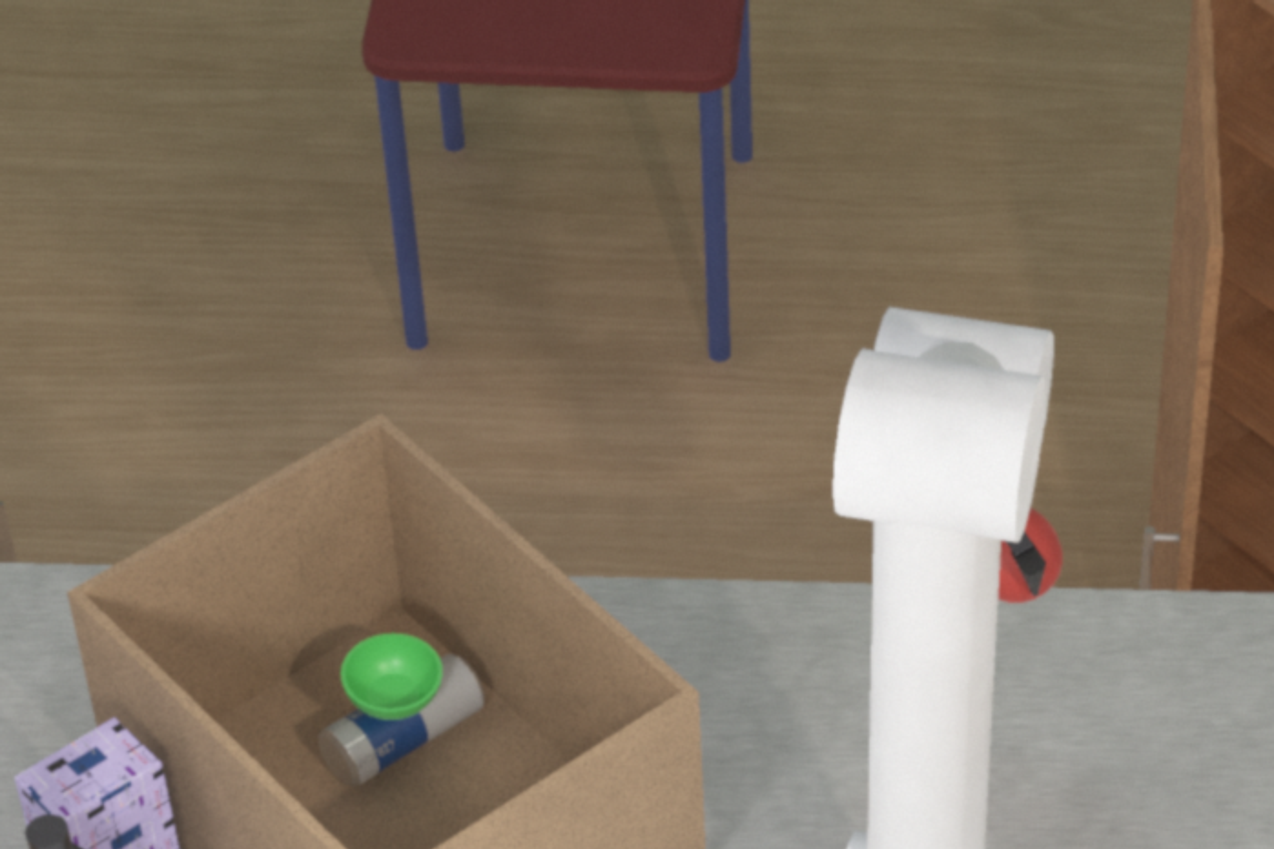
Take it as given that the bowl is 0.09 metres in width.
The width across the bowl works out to 0.09 metres.
